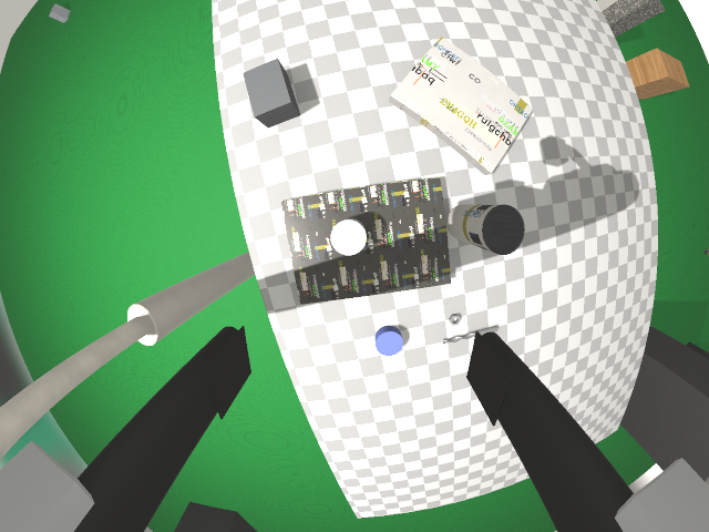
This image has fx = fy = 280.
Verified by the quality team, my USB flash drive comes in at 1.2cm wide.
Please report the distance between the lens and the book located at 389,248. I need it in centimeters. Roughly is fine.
37
